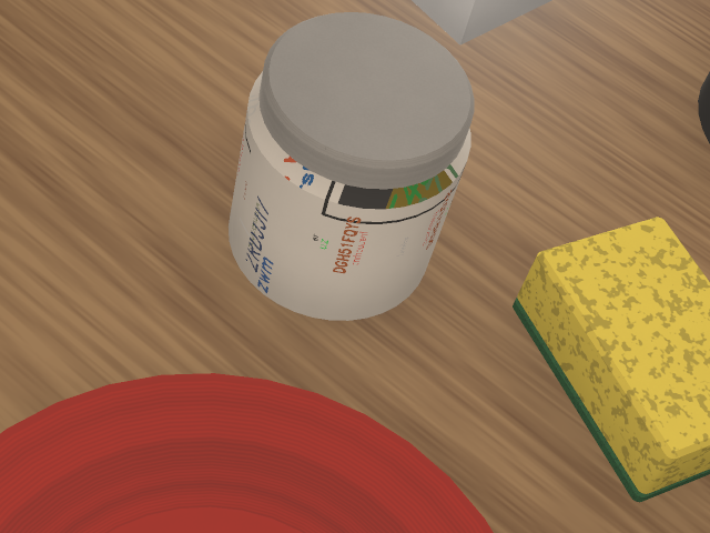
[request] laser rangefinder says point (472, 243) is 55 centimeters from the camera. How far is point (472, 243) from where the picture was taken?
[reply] 55 centimeters
